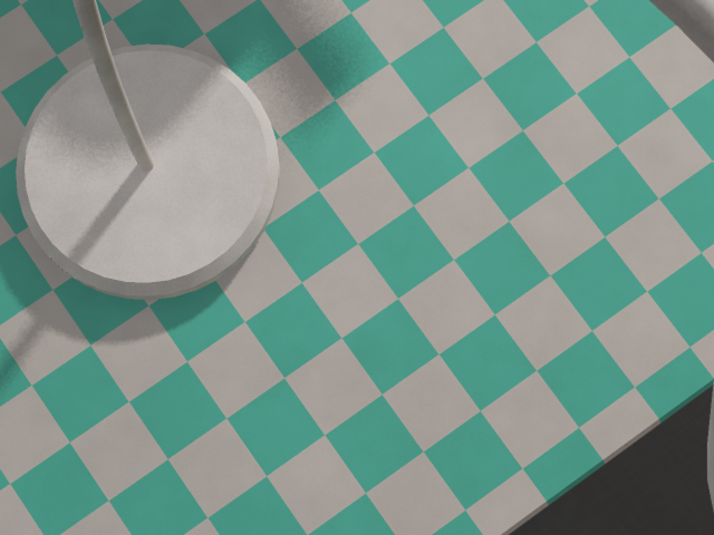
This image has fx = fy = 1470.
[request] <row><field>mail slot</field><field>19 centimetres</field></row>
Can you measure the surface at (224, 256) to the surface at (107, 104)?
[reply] About 9 centimetres.
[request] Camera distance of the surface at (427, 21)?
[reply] About 70 centimetres.
